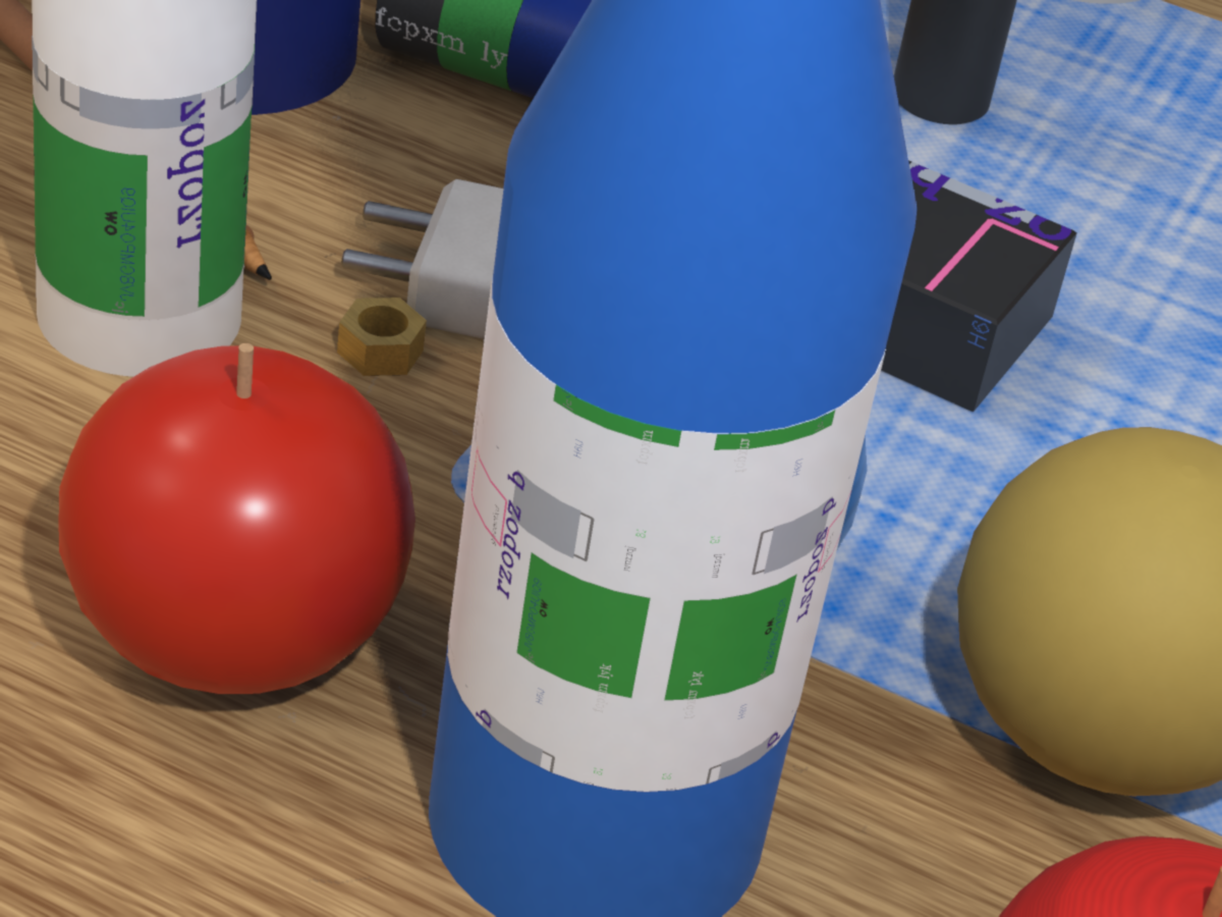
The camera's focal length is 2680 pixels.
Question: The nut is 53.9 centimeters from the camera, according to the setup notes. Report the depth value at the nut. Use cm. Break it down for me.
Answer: Depth = 53.9 cm (as stated)
So the depth is 53.9 cm.
